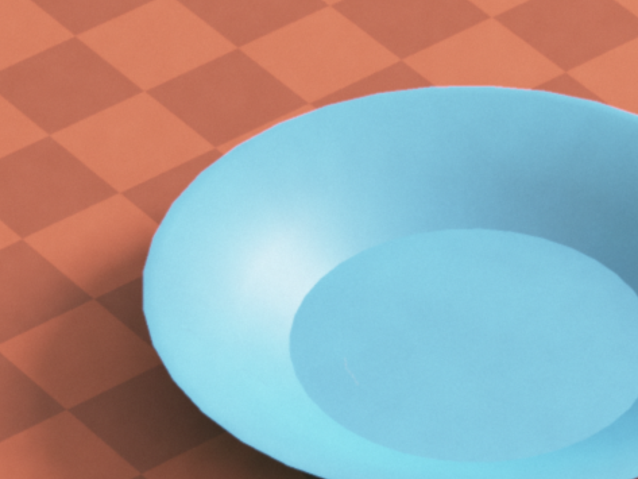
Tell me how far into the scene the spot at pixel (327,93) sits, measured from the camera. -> About 4.8 ft from the camera.
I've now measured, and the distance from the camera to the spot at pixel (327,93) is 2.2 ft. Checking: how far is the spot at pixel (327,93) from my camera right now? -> 2.2 ft from the camera.
